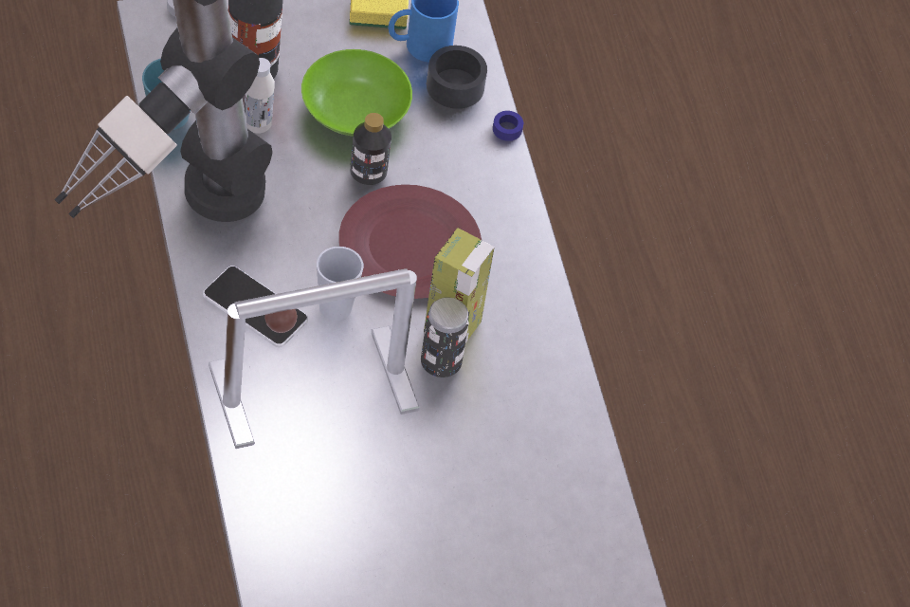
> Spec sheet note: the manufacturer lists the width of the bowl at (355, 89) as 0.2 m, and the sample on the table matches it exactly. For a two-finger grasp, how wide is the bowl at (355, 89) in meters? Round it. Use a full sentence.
Measured across, the bowl at (355, 89) comes to 0.2 m.
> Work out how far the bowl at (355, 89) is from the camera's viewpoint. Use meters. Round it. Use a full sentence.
The z-distance from the camera to the bowl at (355, 89) is 5.3 m.
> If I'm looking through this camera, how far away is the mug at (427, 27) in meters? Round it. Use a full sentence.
The distance between the lens and the mug at (427, 27) is 5.3 m.
